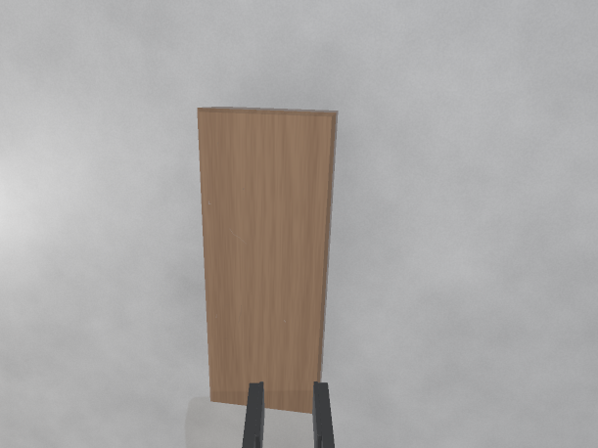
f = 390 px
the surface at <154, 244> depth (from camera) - 20 cm.
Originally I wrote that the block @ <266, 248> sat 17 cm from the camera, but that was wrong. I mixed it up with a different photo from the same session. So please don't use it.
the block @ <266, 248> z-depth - 16 cm.
